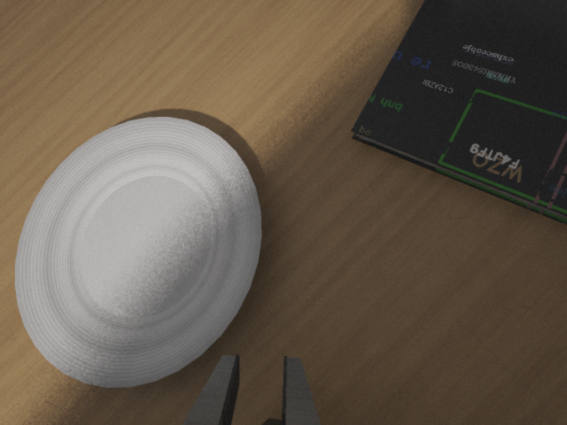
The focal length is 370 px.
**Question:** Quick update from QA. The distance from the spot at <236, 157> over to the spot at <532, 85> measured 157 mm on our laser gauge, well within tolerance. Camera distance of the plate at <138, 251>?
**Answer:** 220 mm

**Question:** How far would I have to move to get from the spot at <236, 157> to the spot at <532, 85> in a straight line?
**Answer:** 157 mm

